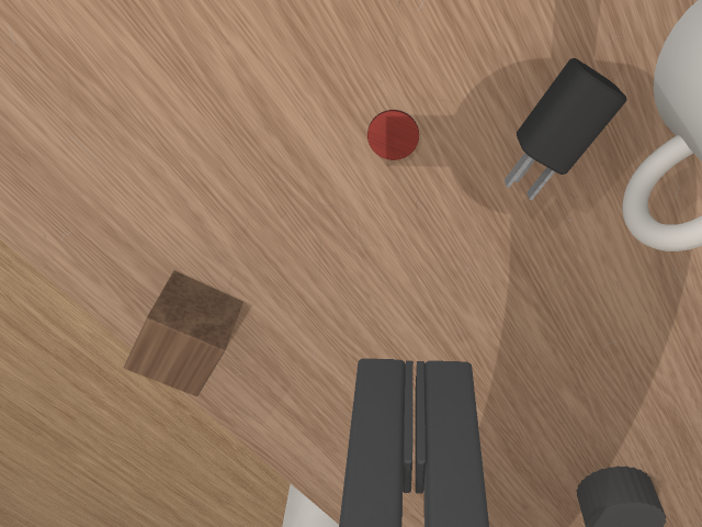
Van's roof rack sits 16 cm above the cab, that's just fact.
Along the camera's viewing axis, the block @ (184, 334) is 29 cm out.
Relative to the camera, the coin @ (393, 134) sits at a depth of 26 cm.
